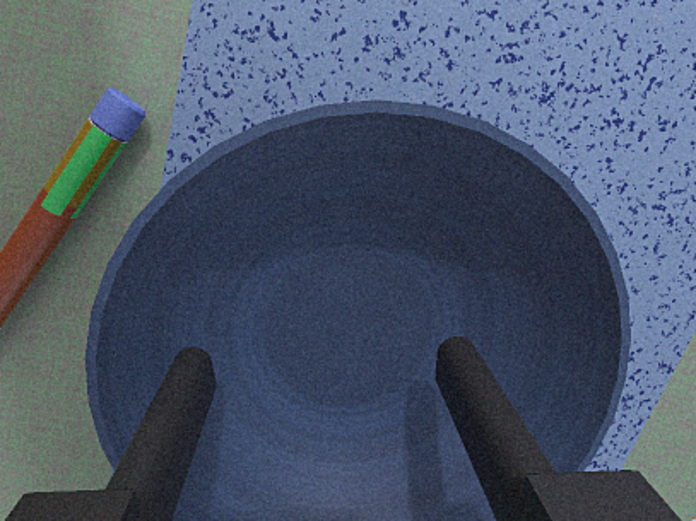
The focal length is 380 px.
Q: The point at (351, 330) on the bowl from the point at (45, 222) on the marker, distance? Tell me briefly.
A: It comes to 120 millimeters.
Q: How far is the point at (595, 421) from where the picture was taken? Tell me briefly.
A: Approximately 138 millimeters.
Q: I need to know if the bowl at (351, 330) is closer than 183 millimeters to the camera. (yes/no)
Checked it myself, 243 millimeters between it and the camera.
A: no
